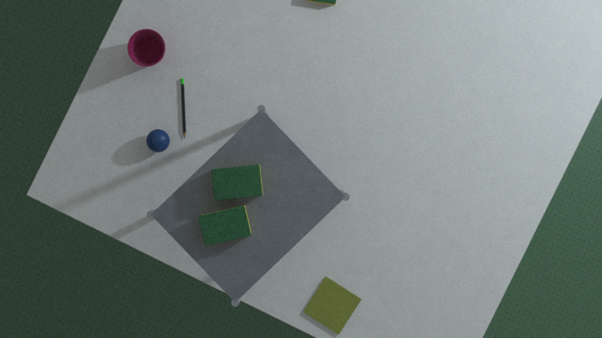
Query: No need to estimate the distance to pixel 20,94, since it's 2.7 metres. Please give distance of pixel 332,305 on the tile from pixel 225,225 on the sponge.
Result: approximately 0.35 metres
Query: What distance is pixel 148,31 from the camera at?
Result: approximately 1.99 metres
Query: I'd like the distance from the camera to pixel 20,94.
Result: 2.7 metres
